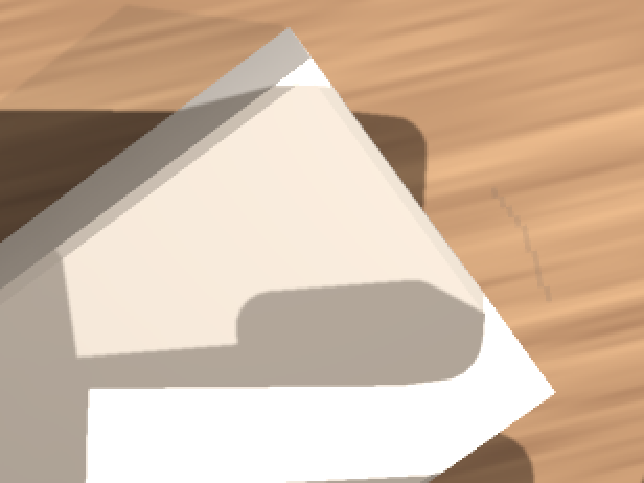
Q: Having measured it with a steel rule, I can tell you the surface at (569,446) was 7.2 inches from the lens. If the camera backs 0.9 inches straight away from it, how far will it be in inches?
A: 8.1 inches
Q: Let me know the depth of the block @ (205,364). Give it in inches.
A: 5.5 inches
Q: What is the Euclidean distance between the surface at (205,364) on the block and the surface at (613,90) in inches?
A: 2.7 inches
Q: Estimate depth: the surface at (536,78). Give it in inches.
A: 6.6 inches
